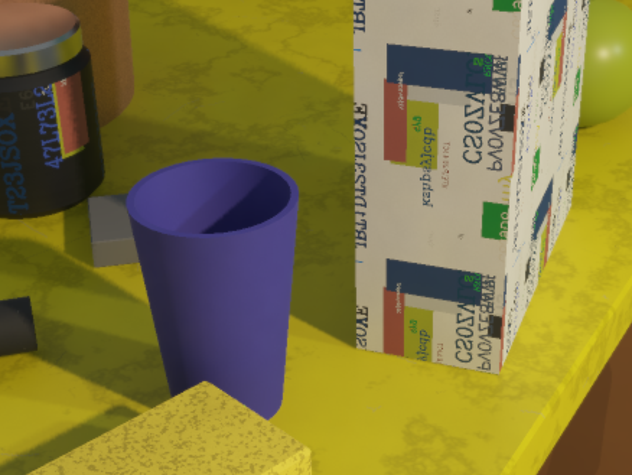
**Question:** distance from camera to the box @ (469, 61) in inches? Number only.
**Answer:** 19.1

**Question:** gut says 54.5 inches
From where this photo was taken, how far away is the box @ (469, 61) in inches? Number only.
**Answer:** 19.1

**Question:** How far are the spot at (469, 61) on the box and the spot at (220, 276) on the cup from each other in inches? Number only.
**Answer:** 4.9

